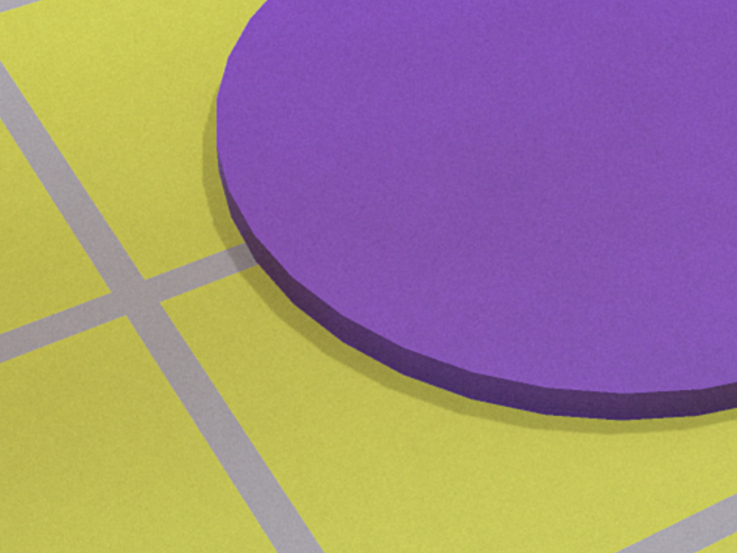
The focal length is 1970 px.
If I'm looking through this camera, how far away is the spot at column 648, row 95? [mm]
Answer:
220 millimetres
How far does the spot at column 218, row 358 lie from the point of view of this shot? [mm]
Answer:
198 millimetres
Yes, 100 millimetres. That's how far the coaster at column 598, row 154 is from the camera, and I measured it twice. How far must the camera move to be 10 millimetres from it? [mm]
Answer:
90 millimetres
